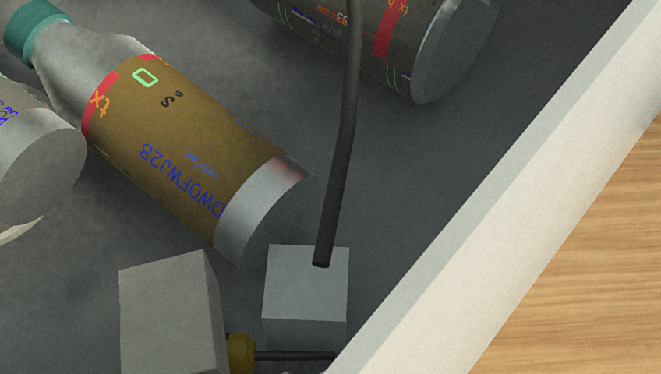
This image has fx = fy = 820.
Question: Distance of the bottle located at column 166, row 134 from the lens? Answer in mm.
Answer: 331 millimeters

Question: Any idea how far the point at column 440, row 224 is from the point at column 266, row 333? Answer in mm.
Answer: 98 millimeters

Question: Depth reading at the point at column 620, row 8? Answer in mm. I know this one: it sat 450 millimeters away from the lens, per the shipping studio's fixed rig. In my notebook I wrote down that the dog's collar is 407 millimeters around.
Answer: 450 millimeters

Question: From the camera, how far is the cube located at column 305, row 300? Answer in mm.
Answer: 320 millimeters

